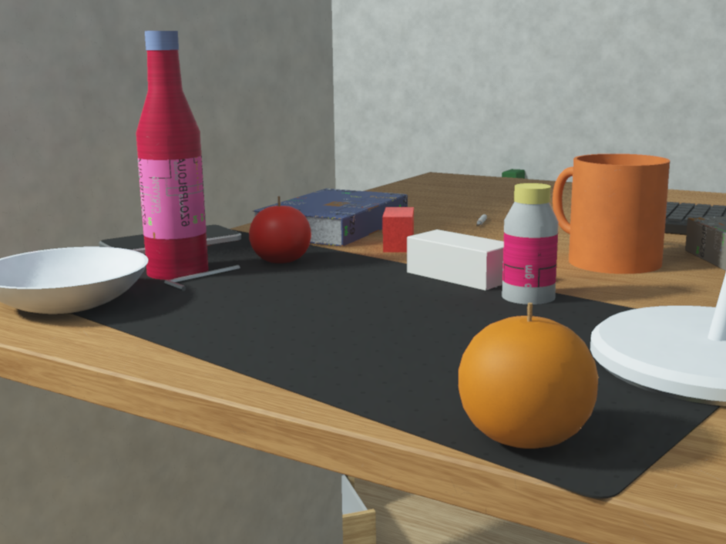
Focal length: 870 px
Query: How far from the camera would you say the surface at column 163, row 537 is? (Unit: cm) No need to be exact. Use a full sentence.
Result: The surface at column 163, row 537 sits 135 cm from the camera.
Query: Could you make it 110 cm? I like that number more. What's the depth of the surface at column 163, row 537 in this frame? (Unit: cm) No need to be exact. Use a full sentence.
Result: In camera coordinates, the surface at column 163, row 537 has a depth of 135 cm.
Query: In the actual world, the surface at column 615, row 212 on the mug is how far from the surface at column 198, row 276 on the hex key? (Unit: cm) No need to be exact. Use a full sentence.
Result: A string stretched from the surface at column 615, row 212 on the mug to the surface at column 198, row 276 on the hex key would measure 40 cm.
